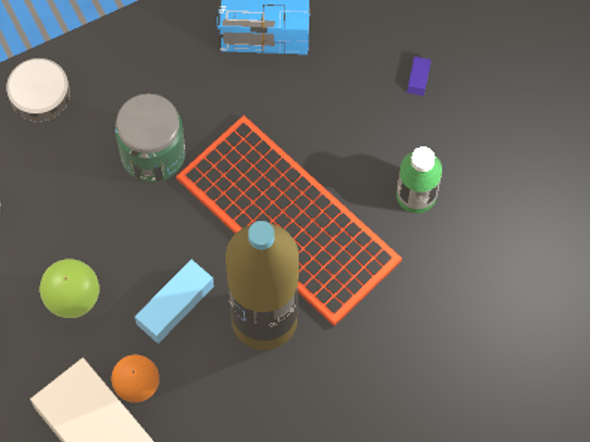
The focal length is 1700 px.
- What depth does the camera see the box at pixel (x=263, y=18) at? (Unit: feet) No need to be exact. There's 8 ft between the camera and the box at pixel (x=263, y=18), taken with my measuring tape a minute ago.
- Based on your figure, 8 ft.
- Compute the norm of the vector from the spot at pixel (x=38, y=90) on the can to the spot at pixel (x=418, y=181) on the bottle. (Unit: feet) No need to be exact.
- Straight line: 2 ft.
